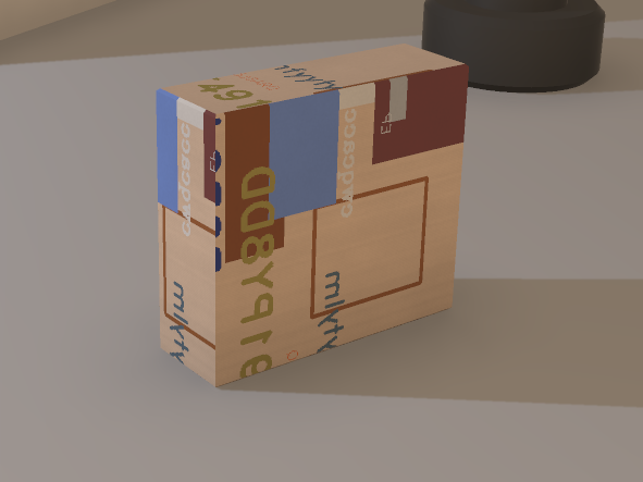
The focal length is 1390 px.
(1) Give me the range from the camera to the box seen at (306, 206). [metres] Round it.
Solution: 0.38 m, roughly.
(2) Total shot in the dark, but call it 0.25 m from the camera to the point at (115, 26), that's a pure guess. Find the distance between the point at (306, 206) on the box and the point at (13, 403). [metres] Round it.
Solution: Close to 0.1 m.
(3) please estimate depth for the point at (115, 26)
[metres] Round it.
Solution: 0.75 m or so.
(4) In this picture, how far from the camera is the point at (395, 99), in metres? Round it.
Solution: Estimated at 0.39 m.
